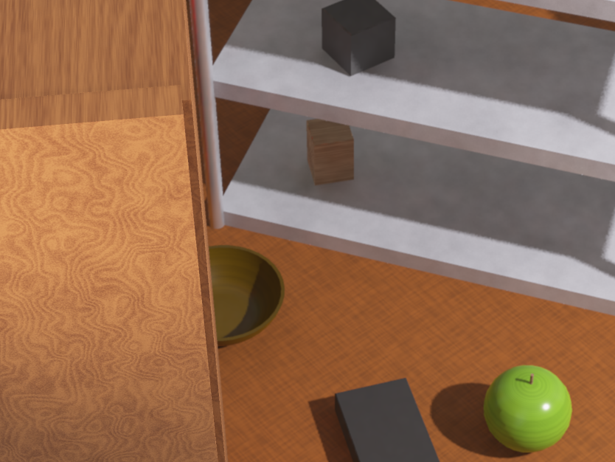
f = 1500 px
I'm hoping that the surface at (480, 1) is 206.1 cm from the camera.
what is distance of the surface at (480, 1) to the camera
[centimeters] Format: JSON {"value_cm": 158.5}
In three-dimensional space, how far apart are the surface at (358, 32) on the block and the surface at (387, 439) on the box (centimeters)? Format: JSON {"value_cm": 32.5}
